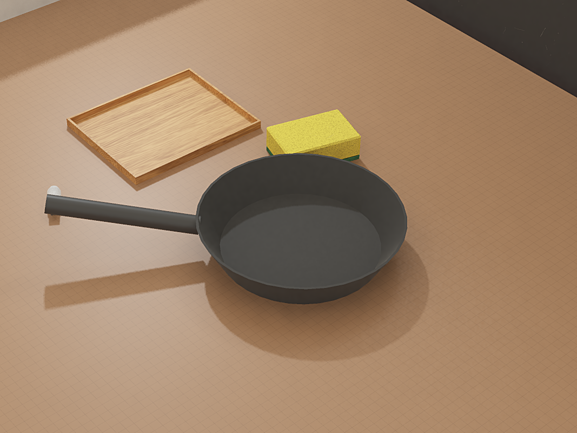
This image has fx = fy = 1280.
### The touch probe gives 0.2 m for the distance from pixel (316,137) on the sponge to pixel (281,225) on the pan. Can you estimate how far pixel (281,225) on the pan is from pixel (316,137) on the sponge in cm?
20

